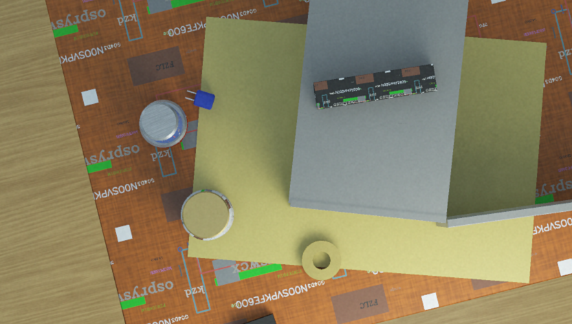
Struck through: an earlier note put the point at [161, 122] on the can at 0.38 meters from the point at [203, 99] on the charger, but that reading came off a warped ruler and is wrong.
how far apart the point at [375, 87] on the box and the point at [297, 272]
0.44 meters.
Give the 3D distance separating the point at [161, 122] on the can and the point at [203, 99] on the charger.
0.15 meters.
